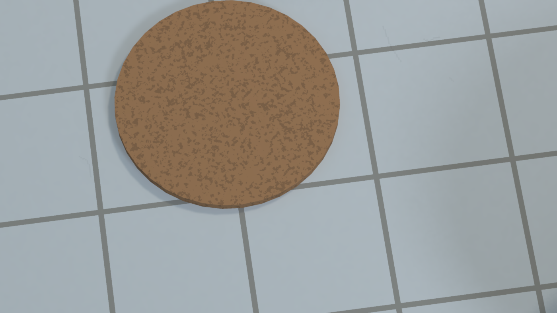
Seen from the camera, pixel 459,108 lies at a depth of 37.4 inches.
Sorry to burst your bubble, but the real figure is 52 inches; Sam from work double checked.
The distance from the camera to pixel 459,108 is 52 inches.
